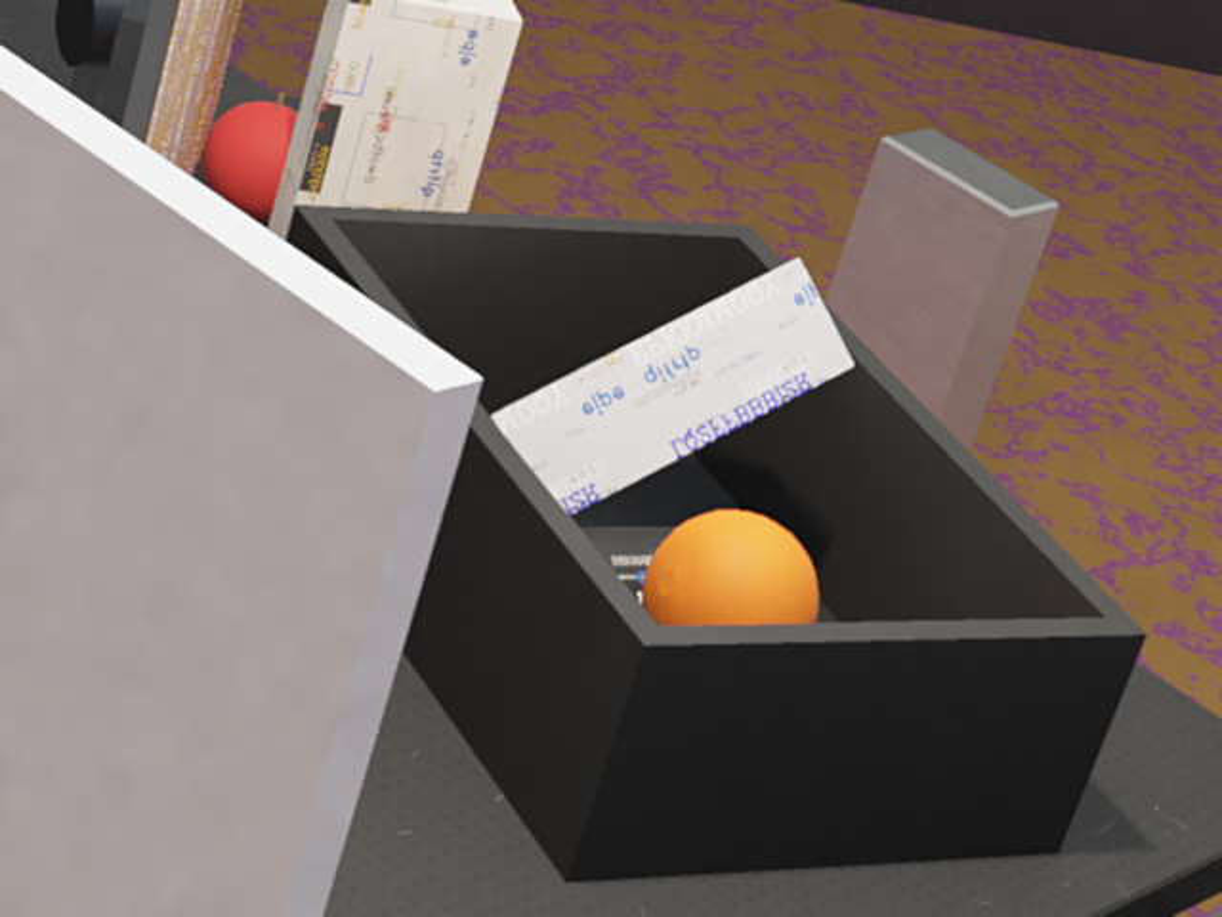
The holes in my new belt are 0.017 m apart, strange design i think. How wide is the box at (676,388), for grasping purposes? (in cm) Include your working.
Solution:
Depth ≈ 172.1 cm
Endpoints: (644, 336), (699, 443)
Span in pixels = √((699 - 644)² + (443 - 336)²) = 120 px
Focal length ≈ 3750 px
Physical span = depth × span in pixels / focal length = 172.1 × 120 / 3750 = 5.5 cm
